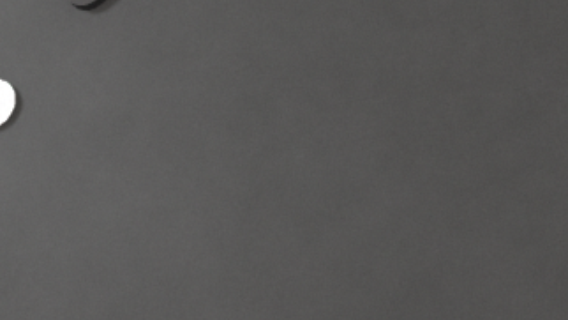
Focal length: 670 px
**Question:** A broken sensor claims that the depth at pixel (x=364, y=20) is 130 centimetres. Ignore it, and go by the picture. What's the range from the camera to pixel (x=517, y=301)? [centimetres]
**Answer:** Approximately 19.7cm

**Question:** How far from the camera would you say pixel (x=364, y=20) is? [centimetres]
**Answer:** Approximately 24.1cm

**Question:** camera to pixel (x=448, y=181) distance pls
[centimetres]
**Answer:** Approximately 21.4cm

